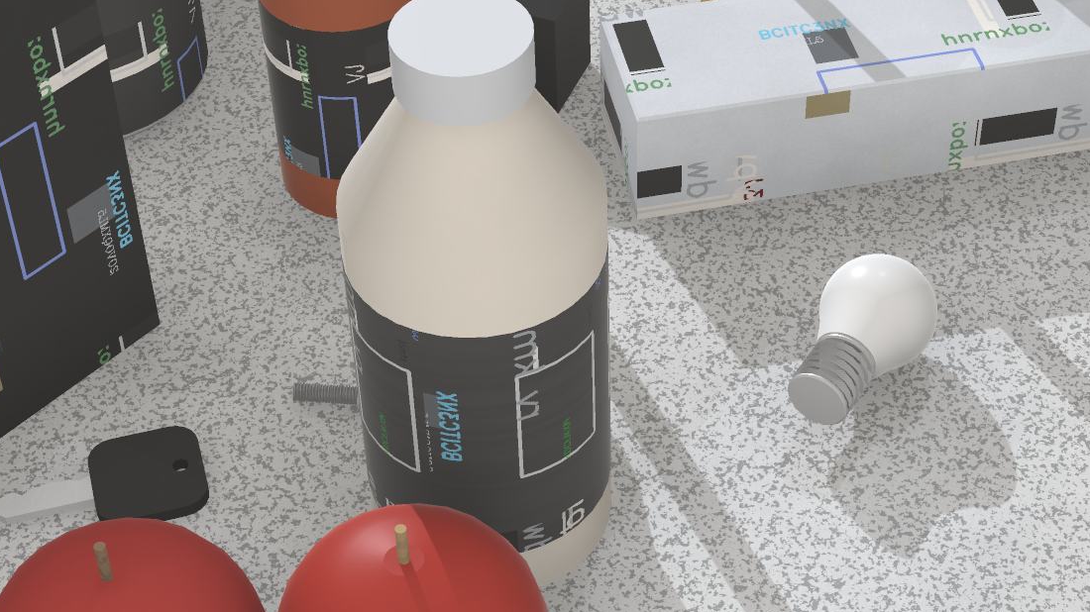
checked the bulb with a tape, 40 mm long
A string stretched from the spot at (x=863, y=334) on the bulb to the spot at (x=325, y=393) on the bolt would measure 117 mm.
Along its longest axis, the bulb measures 40 mm.
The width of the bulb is 22 mm.
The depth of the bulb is 495 mm.
